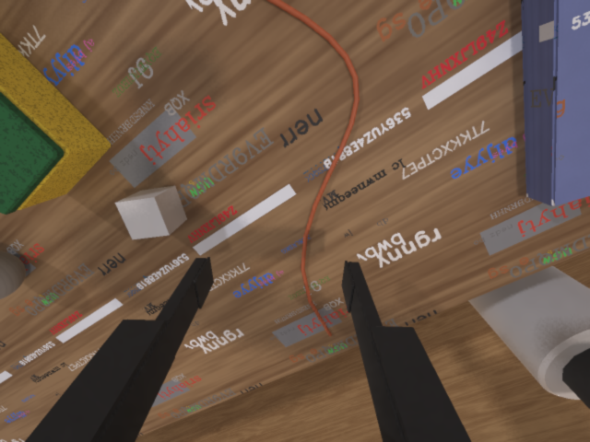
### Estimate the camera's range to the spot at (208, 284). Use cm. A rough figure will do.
14

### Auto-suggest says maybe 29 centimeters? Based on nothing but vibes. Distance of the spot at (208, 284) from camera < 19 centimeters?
Yes

